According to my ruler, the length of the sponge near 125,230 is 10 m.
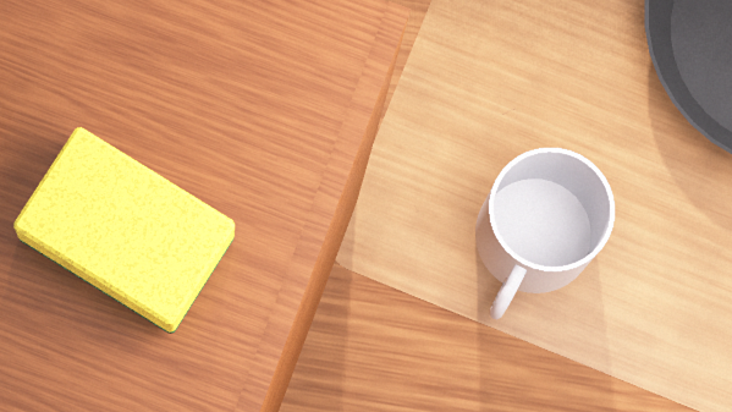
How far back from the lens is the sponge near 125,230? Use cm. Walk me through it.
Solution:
10 m can't be right, so I'll go by the picture.
Physical size ≈ 10.2 cm
Opposite edges: (43, 178), (207, 281)
Apparent size = √((207 − 43)² + (281 − 178)²) = 194 px
Focal length ≈ 2600 px
Depth = focal length × physical size / apparent size = 2600 × 10.2 / 194 = 136.7 cm
